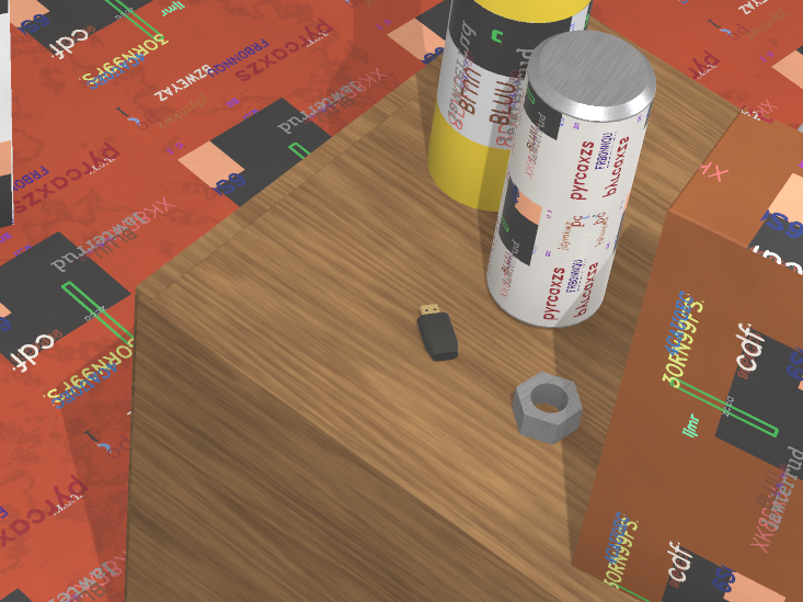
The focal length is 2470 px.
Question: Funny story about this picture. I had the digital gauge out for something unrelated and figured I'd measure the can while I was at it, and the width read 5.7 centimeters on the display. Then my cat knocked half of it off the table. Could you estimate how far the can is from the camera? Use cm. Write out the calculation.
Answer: Physical size = 5.7 cm (from the question)
Opposite edges: (509, 164), (629, 194)
Size in the image = √((629 - 509)² + (194 - 164)²) = 124 px
Depth = focal length × physical size / size in the image = 2470 × 5.7 / 124 = 113.5 cm
